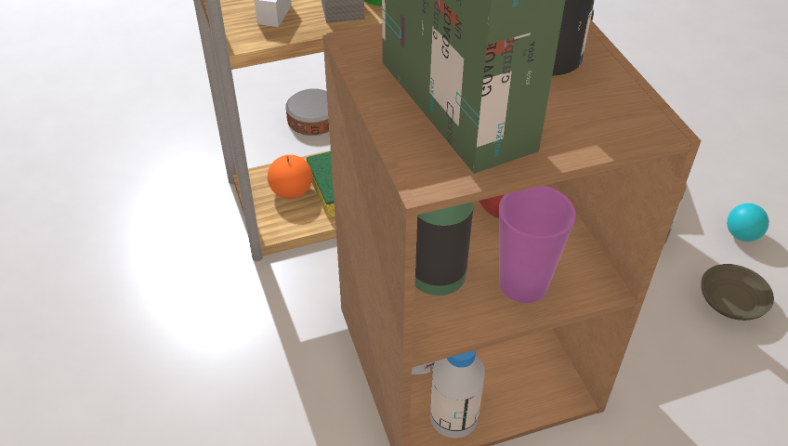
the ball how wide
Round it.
5cm or so.
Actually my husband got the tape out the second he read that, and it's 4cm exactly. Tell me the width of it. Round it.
4cm, as you mentioned.
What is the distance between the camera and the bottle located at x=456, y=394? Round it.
The depth is 65cm.
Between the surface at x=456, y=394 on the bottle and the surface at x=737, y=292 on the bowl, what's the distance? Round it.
34cm
